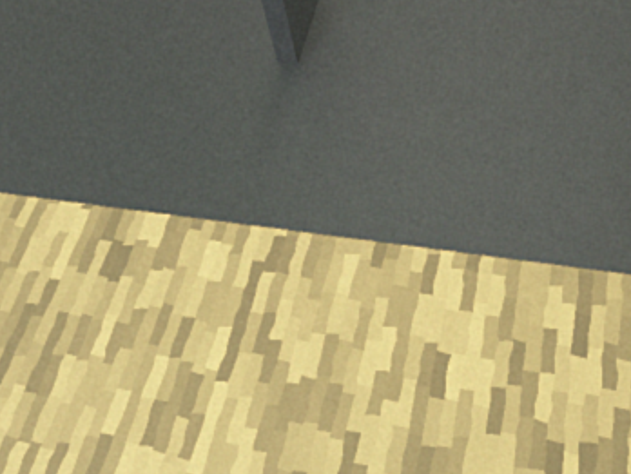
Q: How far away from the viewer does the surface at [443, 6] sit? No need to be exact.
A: approximately 156 centimetres
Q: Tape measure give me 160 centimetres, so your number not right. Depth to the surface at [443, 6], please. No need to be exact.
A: 160 centimetres
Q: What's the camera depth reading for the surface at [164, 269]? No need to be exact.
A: approximately 47 centimetres
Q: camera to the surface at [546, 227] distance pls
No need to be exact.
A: approximately 128 centimetres
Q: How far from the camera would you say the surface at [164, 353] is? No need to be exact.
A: approximately 44 centimetres
